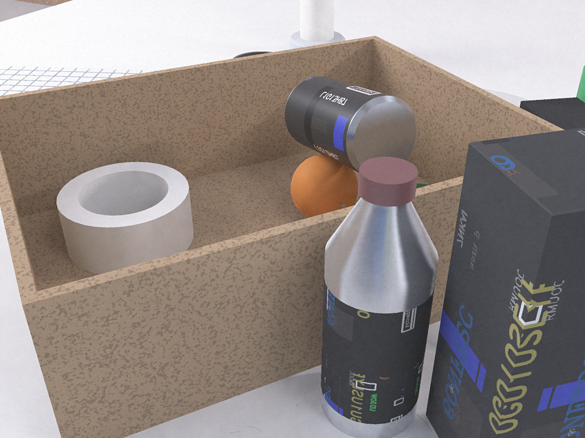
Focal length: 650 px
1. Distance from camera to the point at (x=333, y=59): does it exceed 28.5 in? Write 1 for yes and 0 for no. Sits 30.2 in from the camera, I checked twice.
1
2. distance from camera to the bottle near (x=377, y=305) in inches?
15.2
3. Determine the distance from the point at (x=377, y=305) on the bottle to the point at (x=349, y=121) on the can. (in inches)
8.6
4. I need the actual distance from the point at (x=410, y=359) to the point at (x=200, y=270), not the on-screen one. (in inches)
5.7
